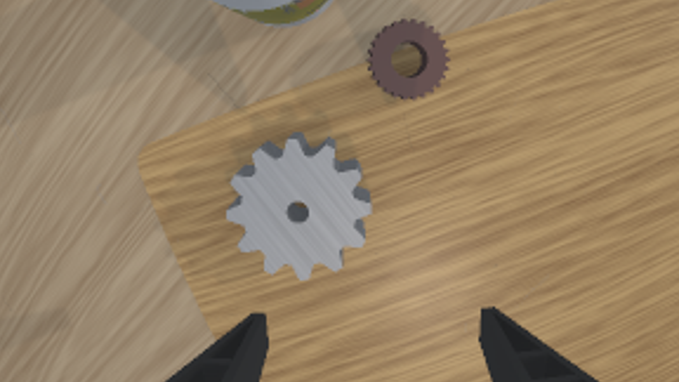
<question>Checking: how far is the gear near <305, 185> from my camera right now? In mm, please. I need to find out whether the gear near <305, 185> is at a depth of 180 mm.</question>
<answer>approximately 169 mm</answer>
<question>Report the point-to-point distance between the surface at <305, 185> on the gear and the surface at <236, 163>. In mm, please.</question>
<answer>approximately 34 mm</answer>
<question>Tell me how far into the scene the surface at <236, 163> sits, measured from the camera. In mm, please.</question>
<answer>approximately 188 mm</answer>
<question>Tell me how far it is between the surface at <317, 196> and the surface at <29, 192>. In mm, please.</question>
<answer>approximately 128 mm</answer>
